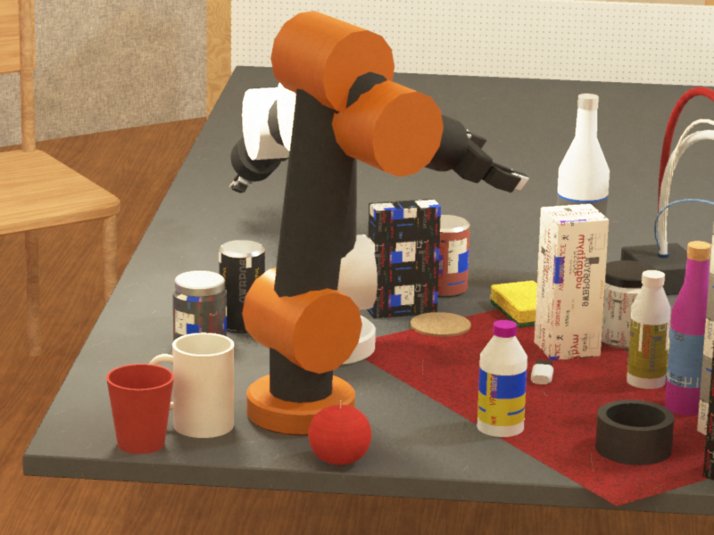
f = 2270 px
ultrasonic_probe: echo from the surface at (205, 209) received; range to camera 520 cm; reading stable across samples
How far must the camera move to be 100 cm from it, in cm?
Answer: 420
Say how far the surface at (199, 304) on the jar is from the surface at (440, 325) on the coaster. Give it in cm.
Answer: 51
